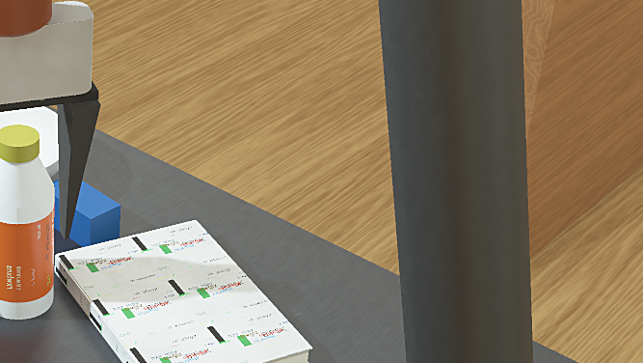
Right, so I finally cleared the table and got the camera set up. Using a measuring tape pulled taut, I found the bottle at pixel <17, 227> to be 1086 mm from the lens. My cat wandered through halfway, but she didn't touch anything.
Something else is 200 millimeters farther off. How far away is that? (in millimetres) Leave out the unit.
1286
